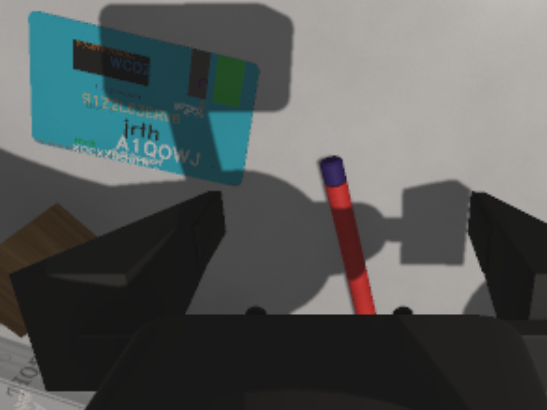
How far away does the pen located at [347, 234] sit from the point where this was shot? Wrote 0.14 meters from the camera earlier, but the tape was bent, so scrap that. about 0.188 meters
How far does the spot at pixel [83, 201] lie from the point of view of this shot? about 0.22 meters
